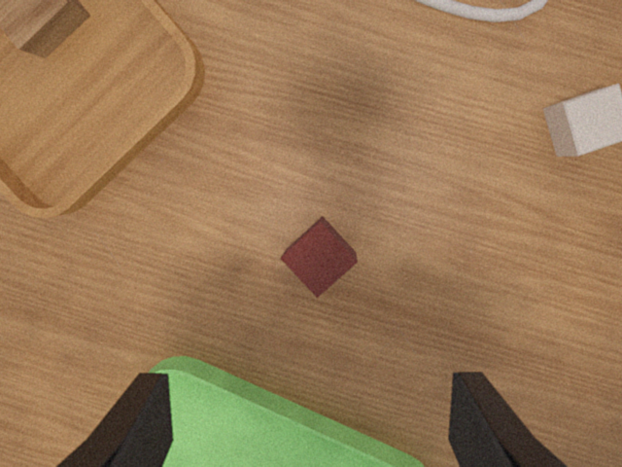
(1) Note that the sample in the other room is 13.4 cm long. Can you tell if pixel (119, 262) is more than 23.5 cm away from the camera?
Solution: Yes.
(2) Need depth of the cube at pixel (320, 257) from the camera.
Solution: Approx. 29.2 cm.
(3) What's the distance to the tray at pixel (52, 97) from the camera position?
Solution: Approx. 31.8 cm.
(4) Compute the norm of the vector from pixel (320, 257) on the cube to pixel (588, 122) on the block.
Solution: Approx. 16.6 cm.
